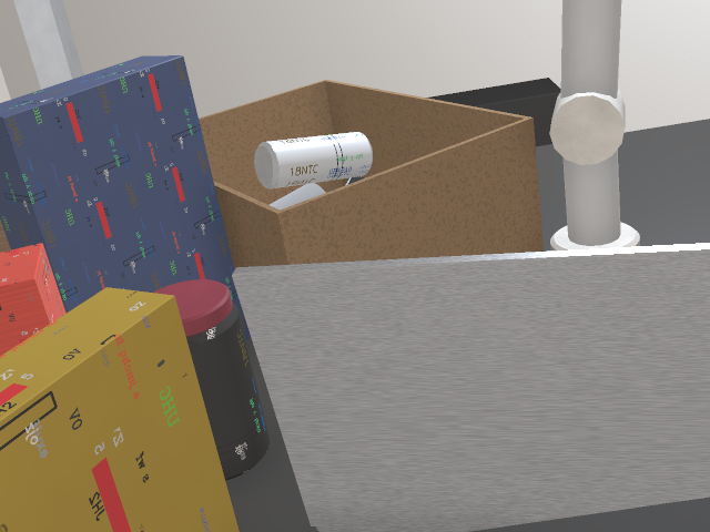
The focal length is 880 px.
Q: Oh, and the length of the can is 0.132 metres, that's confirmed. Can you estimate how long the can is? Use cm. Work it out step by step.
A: Actual size = 13.2 cm (given)
There's nothing to calculate: the length is 13.2 cm.
